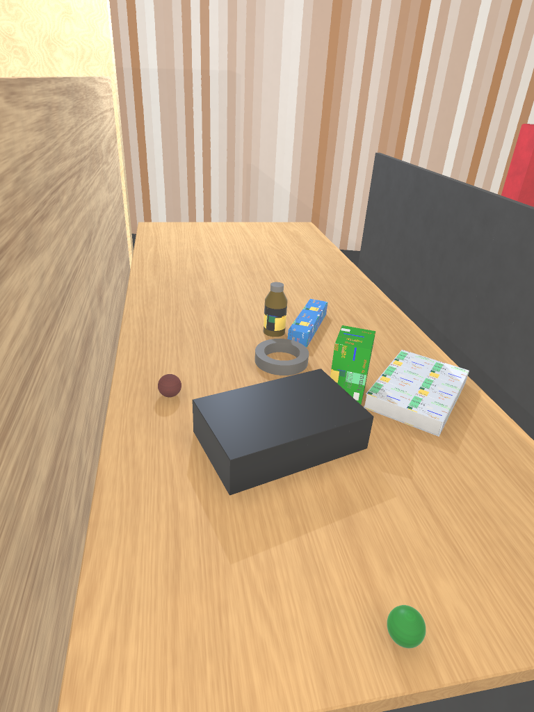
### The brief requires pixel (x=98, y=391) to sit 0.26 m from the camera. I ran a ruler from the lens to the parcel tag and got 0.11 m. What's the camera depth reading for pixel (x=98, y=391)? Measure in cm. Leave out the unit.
103.8

